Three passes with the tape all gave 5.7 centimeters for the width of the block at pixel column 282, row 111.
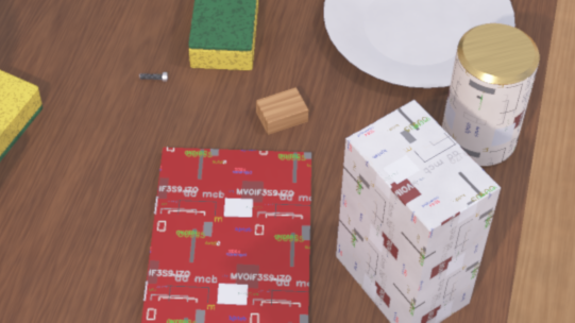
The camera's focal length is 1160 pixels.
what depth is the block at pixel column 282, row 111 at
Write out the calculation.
Actual span = 5.7 cm (given)
Edges: (259, 118), (304, 103)
Span in the image = √((304 - 259)² + (118 - 103)²) = 47 px
Depth = focal length · actual span / span in the image = 1160 · 5.7 / 47 = 140.7 cm
